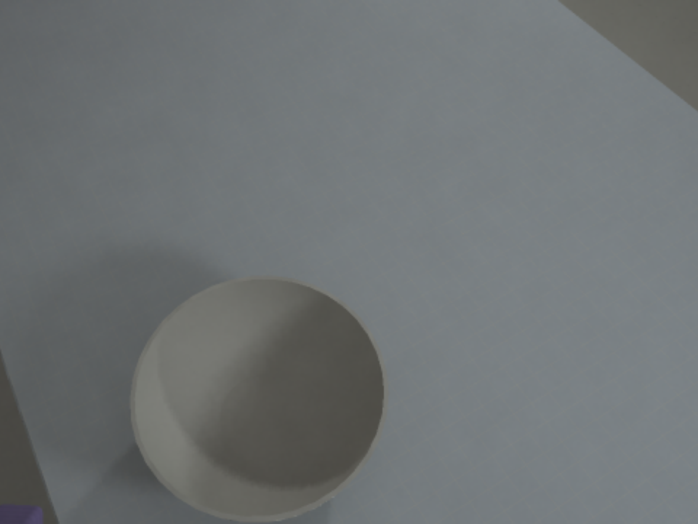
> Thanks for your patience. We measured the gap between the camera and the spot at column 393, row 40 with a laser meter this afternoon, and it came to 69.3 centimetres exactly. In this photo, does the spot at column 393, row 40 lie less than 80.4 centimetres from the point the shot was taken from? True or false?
True
